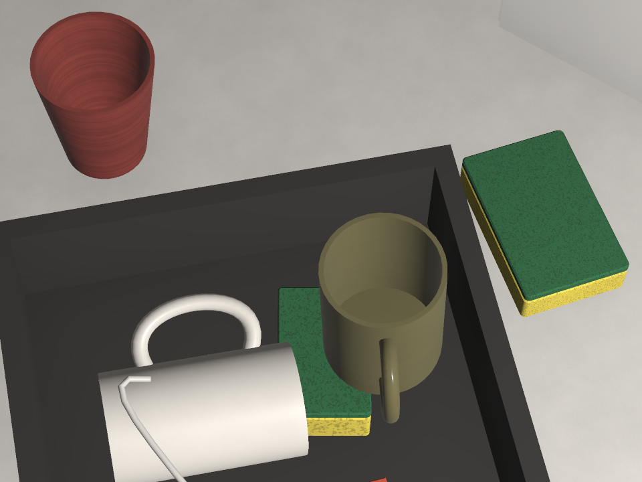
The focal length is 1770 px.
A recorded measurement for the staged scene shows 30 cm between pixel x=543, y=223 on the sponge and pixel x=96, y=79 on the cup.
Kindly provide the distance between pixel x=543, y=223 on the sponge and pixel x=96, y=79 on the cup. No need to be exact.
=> 30 cm.
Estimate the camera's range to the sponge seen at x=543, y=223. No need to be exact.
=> 110 cm.
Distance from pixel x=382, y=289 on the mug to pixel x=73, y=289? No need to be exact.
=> 19 cm.
